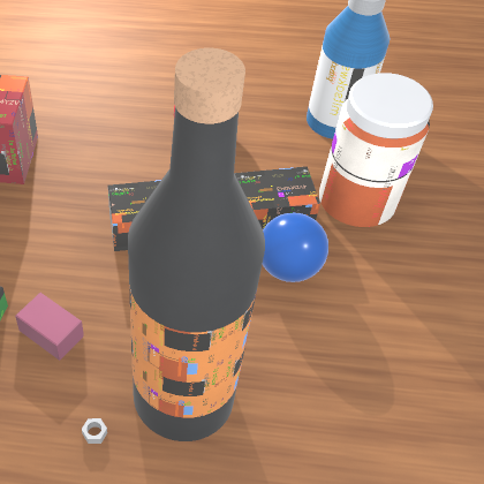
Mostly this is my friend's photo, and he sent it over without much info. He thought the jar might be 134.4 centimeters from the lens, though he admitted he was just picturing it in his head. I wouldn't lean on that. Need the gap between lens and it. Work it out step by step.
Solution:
Actual span ≈ 12.9 cm
Edge pixels: (350, 223), (399, 75)
Apparent span = √((399 - 350)² + (223 - 75)²) = 156 px
Focal length ≈ 730 px
Distance from the camera = focal length · actual span / apparent span = 730 · 12.9 / 156 = 60.4 cm
